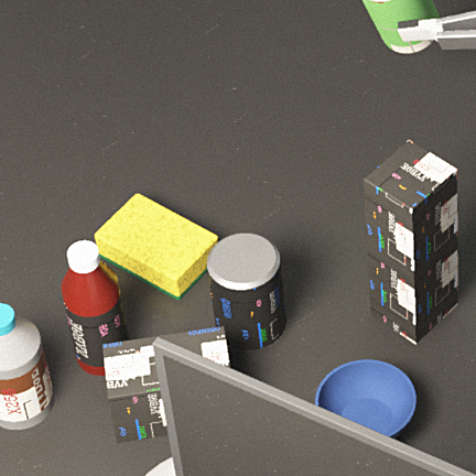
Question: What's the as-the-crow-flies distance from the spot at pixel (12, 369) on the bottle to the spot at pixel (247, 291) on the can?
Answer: 0.8 feet.

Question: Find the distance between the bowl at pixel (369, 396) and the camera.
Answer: 7.2 feet.

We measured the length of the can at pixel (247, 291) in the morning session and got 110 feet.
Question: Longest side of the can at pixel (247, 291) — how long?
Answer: That 110 feet doesn't fit this picture. I'd estimate 0.4 feet.

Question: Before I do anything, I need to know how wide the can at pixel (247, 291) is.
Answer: 0.2 feet.

